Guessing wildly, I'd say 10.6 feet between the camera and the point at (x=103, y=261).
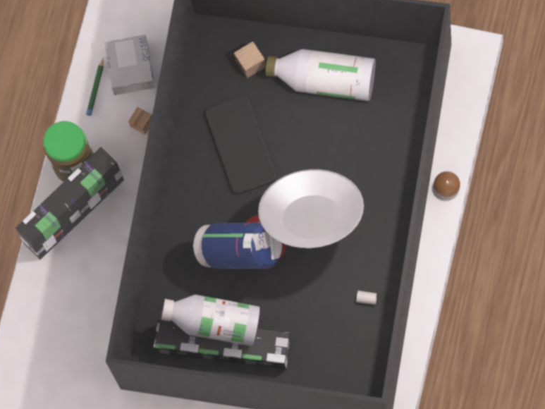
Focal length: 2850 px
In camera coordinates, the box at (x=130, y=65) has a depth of 14.1 feet.
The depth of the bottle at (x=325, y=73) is 13.9 feet.
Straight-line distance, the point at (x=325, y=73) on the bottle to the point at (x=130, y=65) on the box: 1 foot.
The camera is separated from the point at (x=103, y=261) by 13.9 feet.
